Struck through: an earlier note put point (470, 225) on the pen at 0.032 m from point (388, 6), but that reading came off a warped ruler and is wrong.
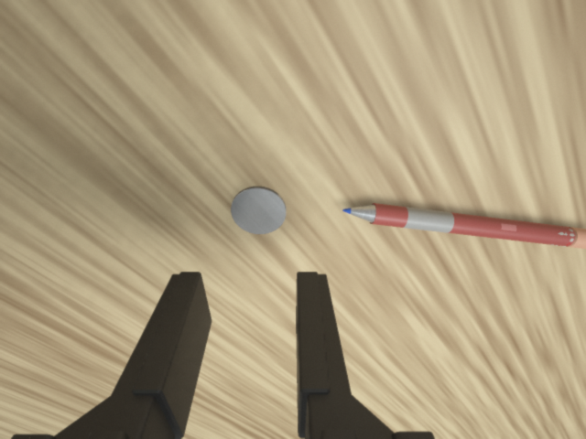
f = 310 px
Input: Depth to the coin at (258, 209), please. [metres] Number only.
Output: 0.122
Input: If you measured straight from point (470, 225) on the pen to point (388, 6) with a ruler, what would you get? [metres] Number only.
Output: 0.082
